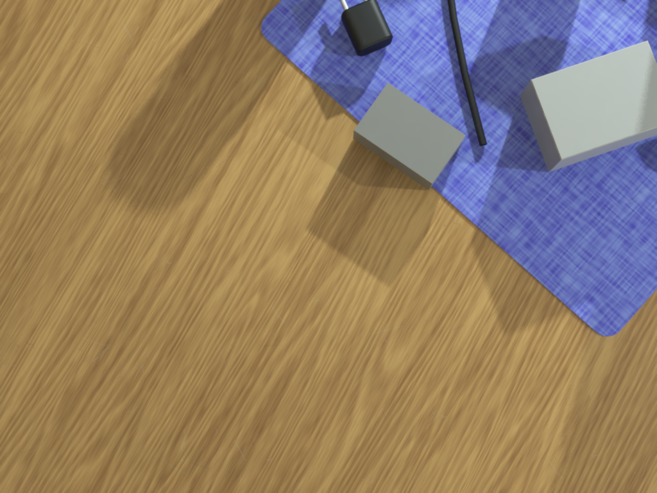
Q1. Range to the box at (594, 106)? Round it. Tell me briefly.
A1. Roughly 88 cm.

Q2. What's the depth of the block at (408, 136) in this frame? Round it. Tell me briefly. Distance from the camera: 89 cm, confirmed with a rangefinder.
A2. According to the information above, 89 cm.

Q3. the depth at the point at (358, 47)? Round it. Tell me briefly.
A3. The camera is 91 cm from the point at (358, 47).

